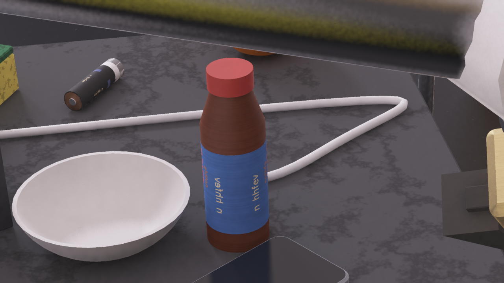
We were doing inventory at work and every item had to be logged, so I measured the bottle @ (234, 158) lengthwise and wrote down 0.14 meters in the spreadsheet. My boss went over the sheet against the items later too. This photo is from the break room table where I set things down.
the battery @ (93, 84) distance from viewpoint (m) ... 1.08
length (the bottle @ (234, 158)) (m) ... 0.14
